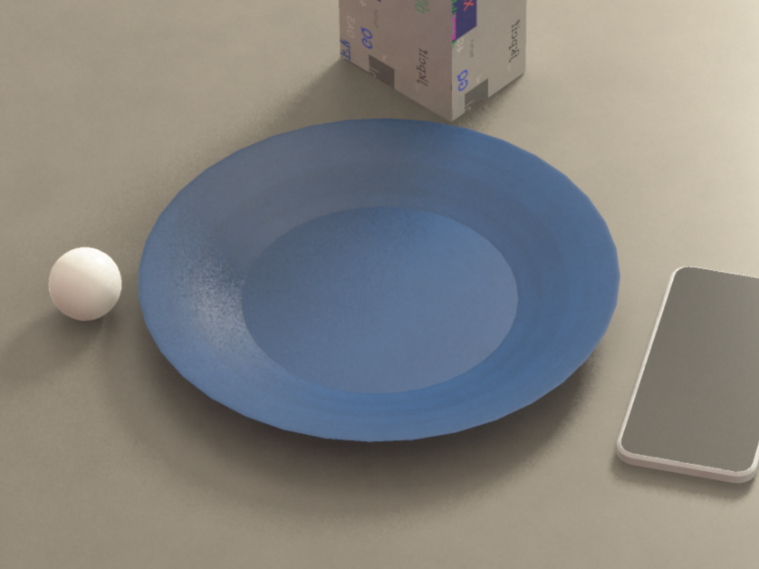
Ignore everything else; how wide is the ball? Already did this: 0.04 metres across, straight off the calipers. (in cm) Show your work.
Real size ≈ 4.0 cm (from the question)
No estimate is needed, so the answer is 4.0 cm.
